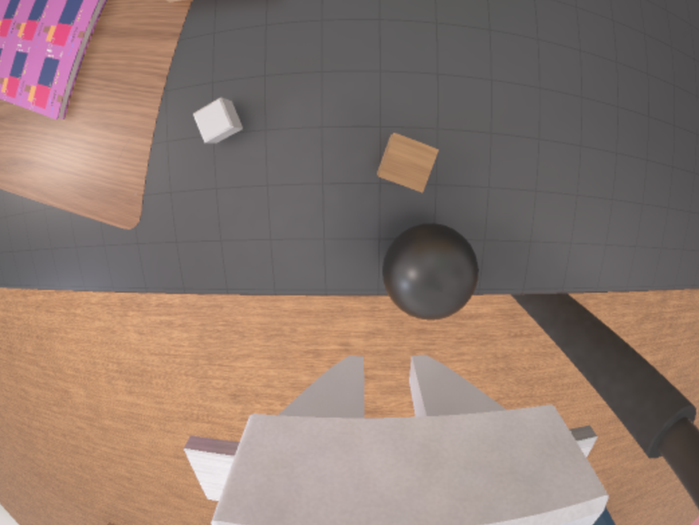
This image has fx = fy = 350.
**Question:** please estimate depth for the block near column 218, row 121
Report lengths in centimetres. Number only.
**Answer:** 18.5

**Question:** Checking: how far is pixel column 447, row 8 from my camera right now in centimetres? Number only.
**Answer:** 17.7

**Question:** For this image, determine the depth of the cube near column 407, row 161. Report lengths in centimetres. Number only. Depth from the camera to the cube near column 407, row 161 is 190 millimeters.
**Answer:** 19

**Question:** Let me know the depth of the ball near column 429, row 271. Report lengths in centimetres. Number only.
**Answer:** 17.9

